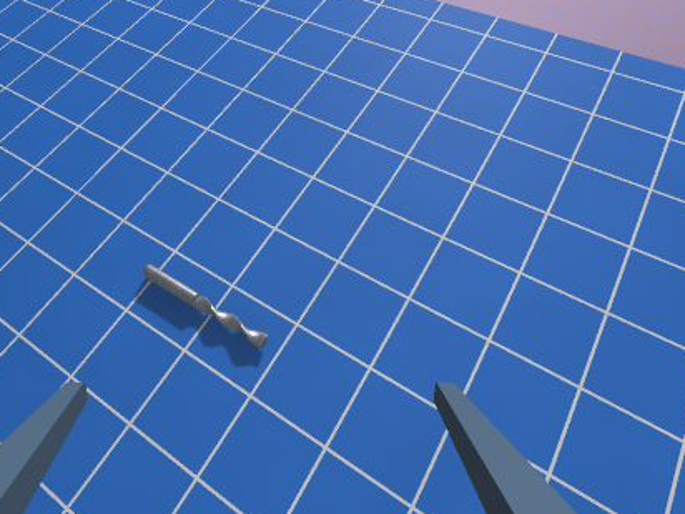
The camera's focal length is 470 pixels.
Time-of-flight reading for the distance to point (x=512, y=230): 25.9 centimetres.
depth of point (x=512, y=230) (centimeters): 25.9
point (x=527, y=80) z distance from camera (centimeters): 30.9
